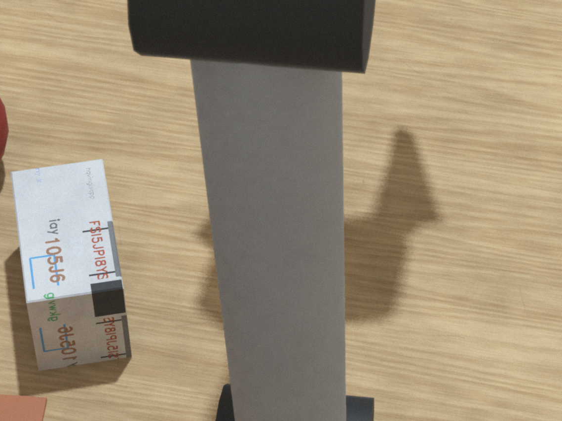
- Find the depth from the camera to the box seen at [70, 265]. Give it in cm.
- It's 101.9 centimetres away.
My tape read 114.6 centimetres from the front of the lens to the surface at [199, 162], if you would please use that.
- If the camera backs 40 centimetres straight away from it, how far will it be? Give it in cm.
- That would be 154.6 centimetres.
